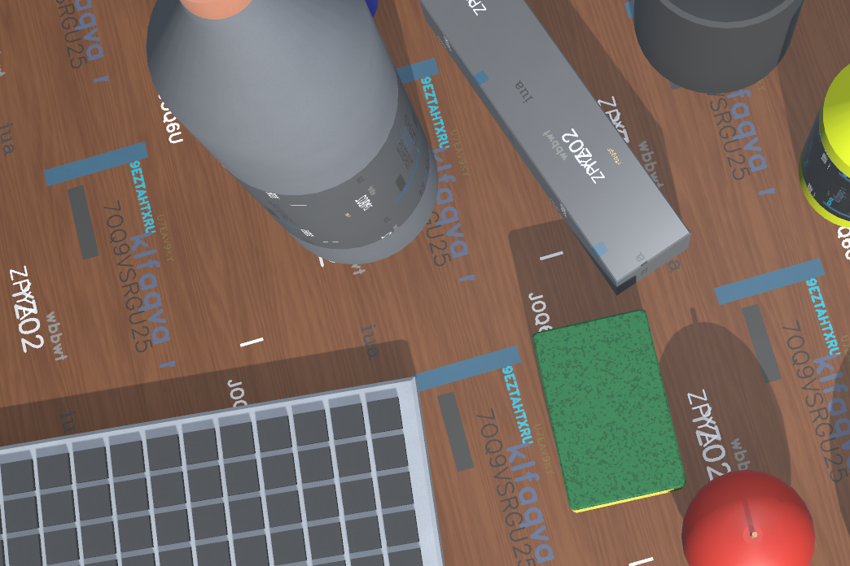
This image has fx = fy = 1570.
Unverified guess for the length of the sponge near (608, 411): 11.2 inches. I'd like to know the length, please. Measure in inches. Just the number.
3.5
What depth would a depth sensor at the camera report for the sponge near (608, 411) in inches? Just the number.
30.2
